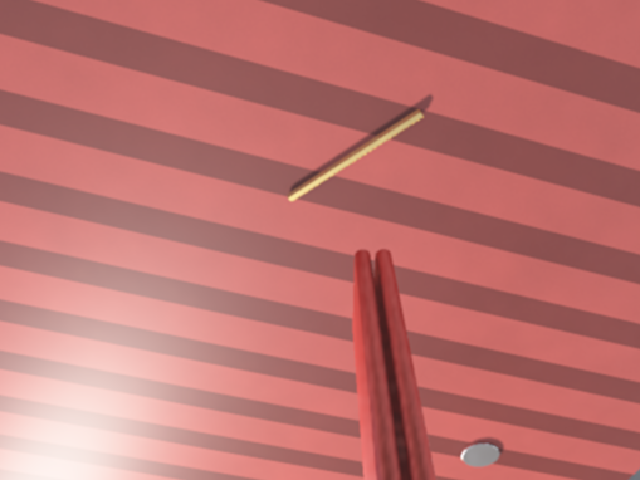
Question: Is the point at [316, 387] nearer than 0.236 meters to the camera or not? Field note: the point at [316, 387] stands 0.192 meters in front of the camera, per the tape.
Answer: Yes.

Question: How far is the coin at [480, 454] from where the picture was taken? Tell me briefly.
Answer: Depth: 0.209 meters.

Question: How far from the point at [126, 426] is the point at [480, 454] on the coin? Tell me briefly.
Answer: It comes to 0.14 meters.

